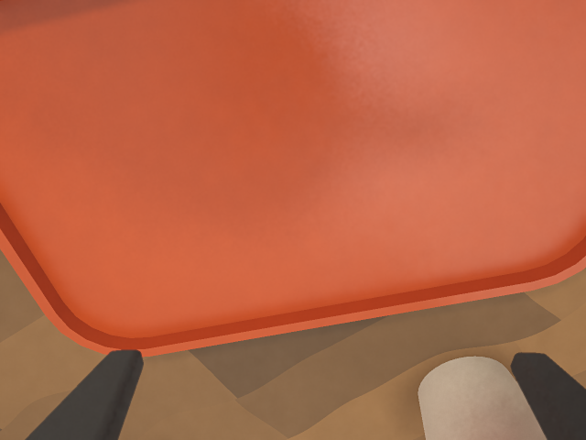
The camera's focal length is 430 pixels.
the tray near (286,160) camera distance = 18.8 cm
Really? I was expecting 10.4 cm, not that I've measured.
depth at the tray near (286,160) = 18.8 cm
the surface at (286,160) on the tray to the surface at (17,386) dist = 21.8 cm
